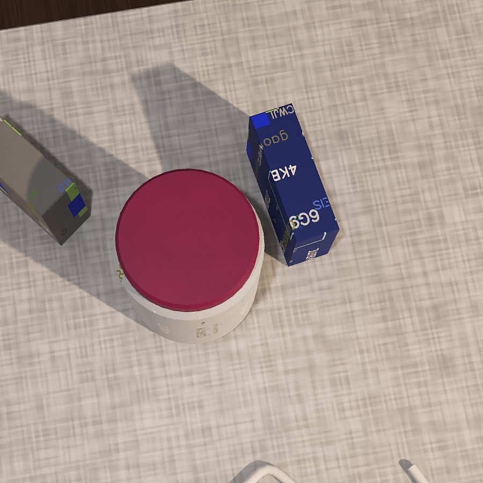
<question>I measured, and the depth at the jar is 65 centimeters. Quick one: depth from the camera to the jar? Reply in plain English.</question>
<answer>The depth of the jar is 65 centimeters.</answer>
